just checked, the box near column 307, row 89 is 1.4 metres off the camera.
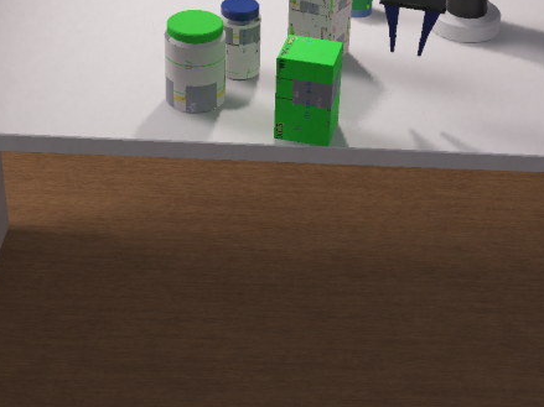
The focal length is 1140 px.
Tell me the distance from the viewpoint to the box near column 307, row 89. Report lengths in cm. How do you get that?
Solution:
Distance ≈ 140.0 cm (given)
So the depth is 140.0 cm.
